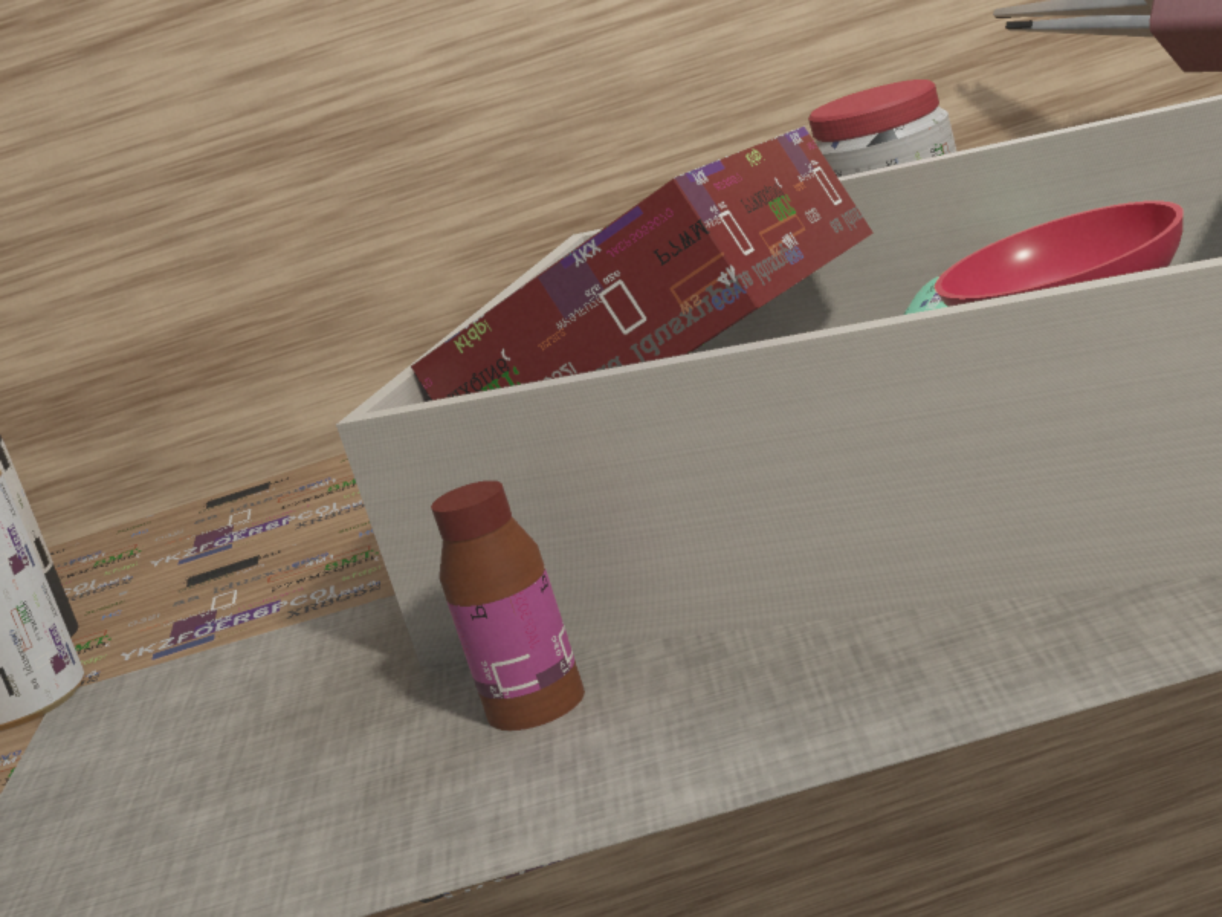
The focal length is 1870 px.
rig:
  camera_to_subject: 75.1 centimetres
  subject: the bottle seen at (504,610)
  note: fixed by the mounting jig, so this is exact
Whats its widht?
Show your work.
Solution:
Distance from the camera = 75.1 cm (as stated)
Opposite edges: (455, 621), (552, 588)
Span in pixels = √((552 − 455)² + (621 − 588)²) = 102 px
True span = distance from the camera × span in pixels / focal length = 75.1 × 102 / 1870 = 4.1 cm
